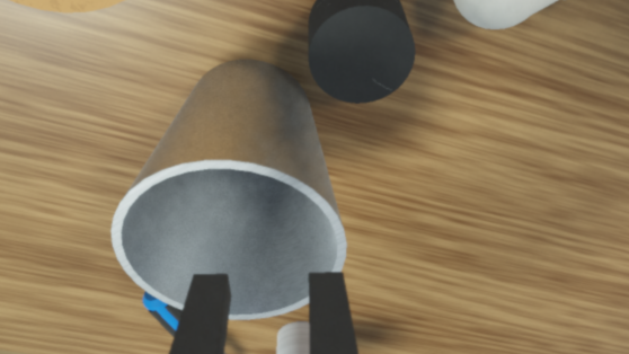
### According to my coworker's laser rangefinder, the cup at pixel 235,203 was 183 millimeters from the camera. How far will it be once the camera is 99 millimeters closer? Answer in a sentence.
It works out to 84 millimeters.

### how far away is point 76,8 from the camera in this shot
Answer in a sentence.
It's 159 millimeters away.

